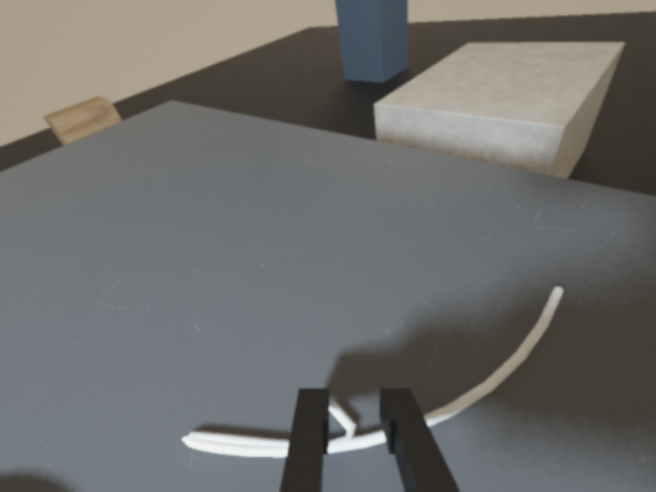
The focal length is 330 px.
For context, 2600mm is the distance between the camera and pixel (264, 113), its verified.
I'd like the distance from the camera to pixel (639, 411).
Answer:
127mm.
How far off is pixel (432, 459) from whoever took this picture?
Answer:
94mm.
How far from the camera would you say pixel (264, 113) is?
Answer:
2600mm.
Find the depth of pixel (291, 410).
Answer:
149mm.
